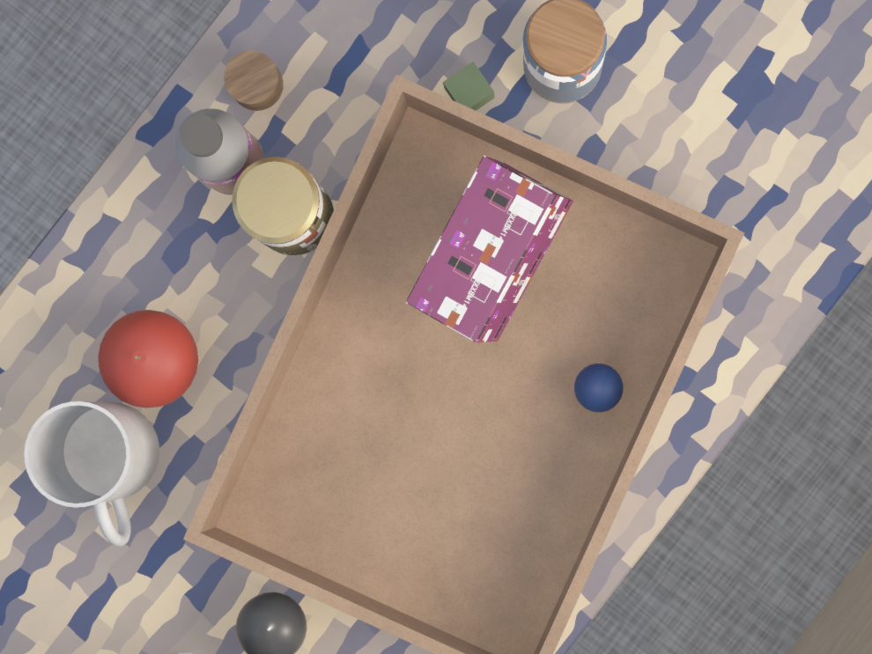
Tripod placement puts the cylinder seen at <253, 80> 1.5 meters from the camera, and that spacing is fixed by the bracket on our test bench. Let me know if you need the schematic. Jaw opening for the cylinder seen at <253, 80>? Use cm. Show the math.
Depth ≈ 150.0 cm (from the question)
Edge pixels: (232, 58), (275, 102)
Span in the image = √((275 - 232)² + (102 - 58)²) = 62 px
Focal length ≈ 1880 px
Physical span = depth × span in the image / focal length = 150.0 × 62 / 1880 = 4.9 cm
